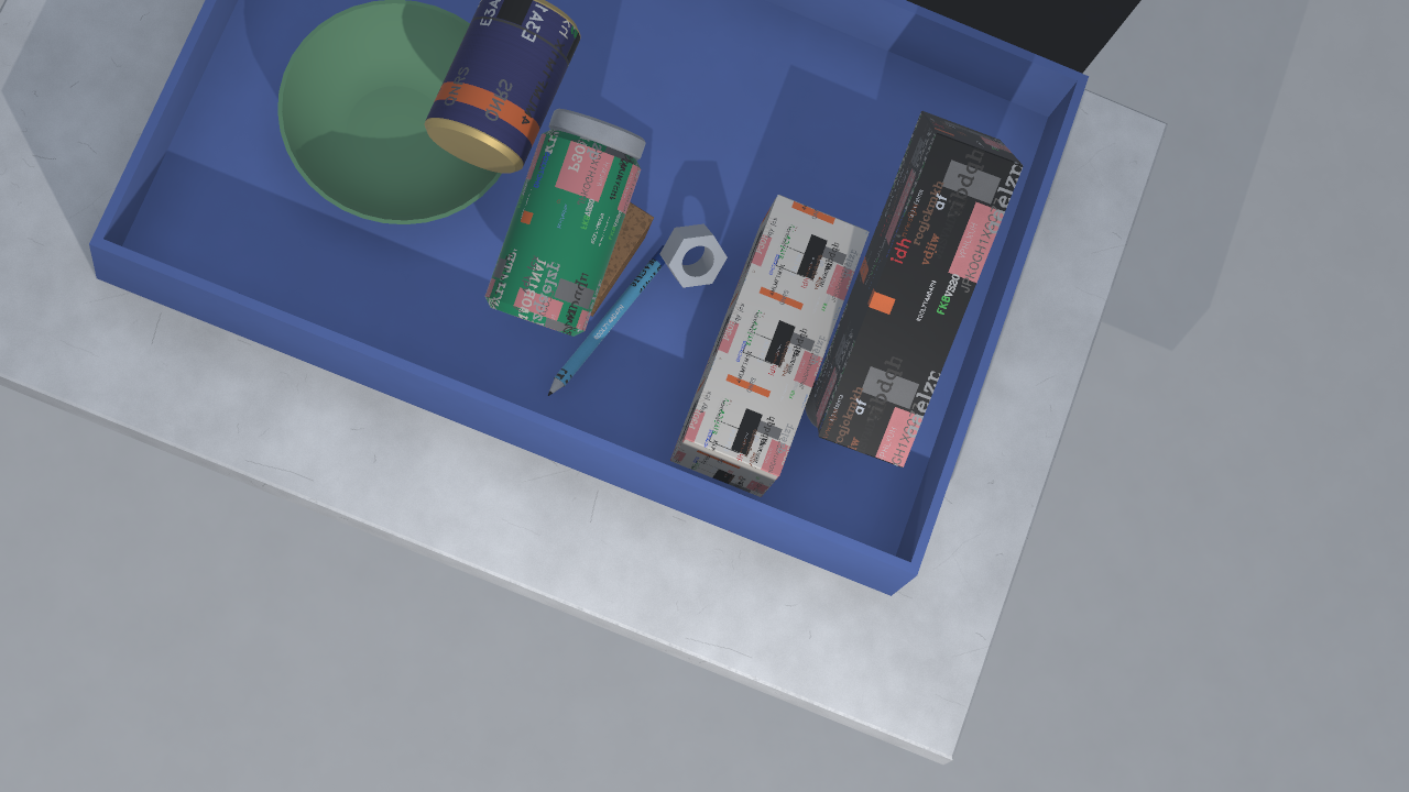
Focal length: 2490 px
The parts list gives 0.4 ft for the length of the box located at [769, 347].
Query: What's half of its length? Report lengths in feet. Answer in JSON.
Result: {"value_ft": 0.2}
